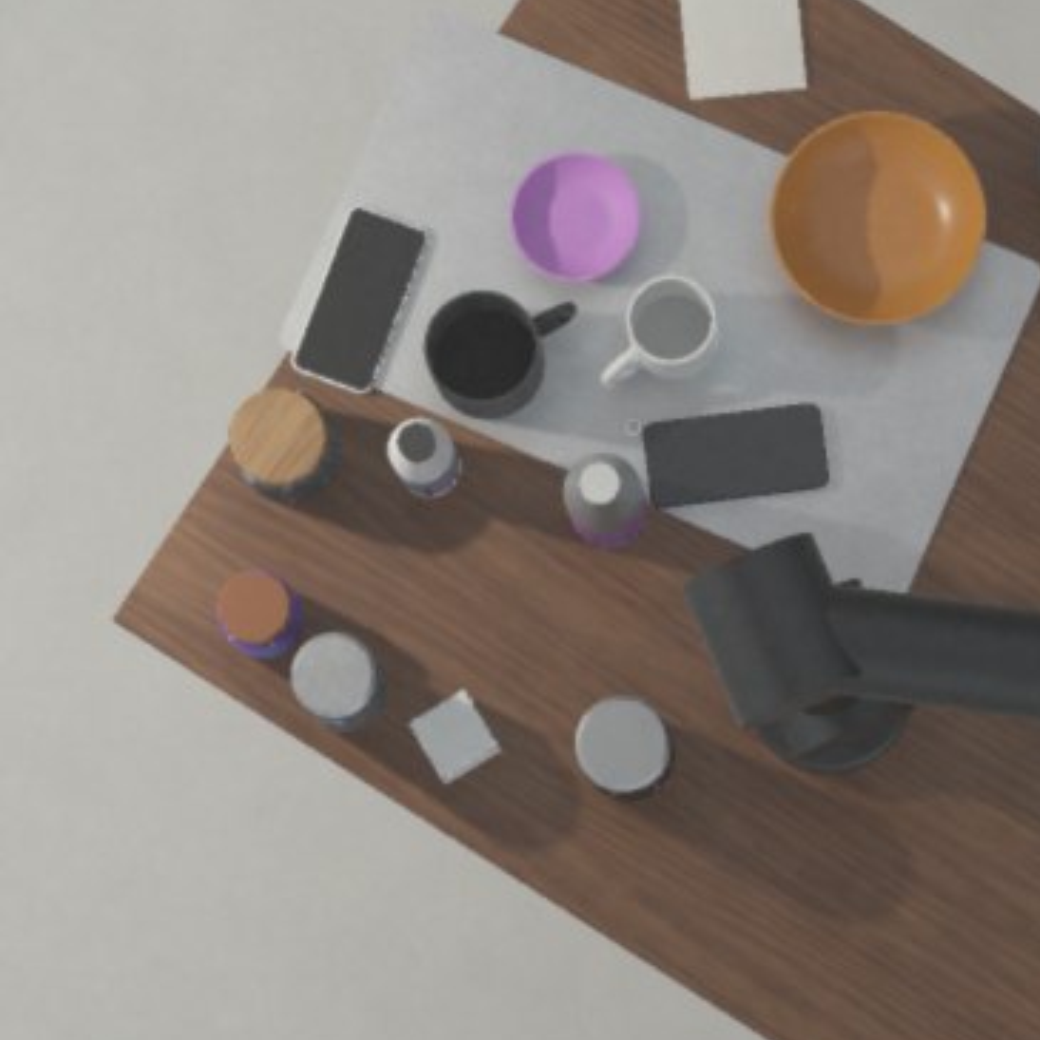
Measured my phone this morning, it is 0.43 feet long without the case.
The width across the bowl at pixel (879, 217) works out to 0.5 feet.
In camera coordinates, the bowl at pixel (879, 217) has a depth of 18 feet.
